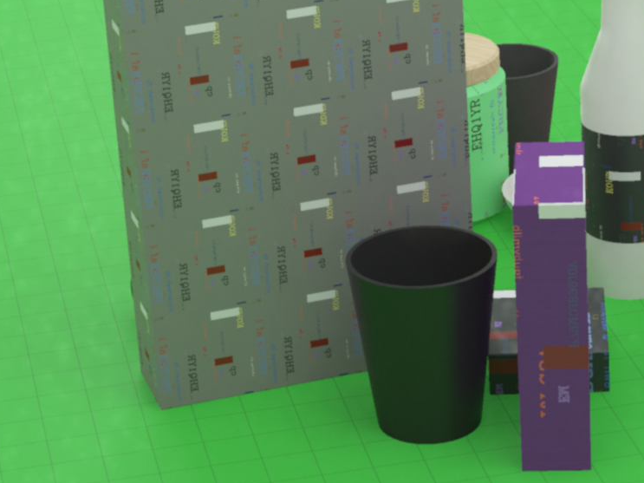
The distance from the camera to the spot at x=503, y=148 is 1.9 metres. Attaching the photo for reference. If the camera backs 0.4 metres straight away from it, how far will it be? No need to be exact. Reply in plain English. It works out to 2.3 metres.
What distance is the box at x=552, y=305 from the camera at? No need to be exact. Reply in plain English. Depth: 1.5 metres.
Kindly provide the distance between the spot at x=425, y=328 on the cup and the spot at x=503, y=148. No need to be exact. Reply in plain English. I get 0.4 metres.
